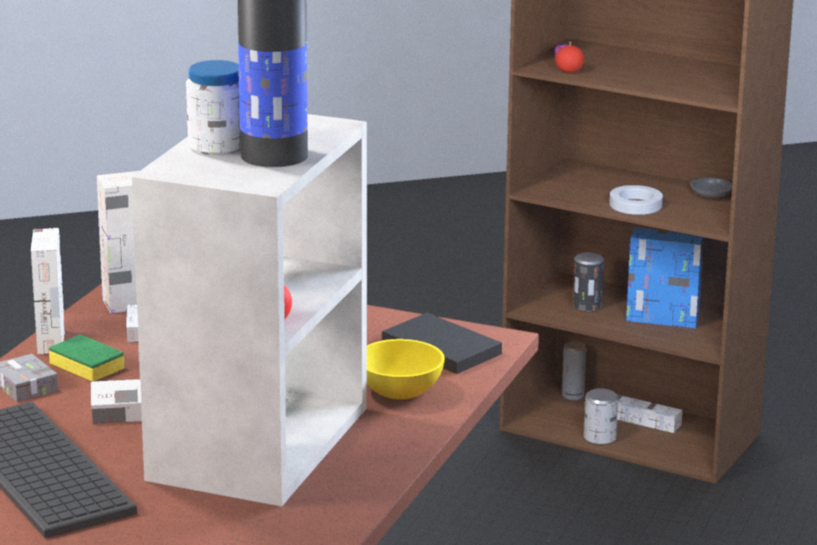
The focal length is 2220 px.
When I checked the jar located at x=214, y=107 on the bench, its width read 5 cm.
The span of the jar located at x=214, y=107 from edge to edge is 5 cm.
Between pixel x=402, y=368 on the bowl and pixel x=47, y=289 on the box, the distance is 40 cm.
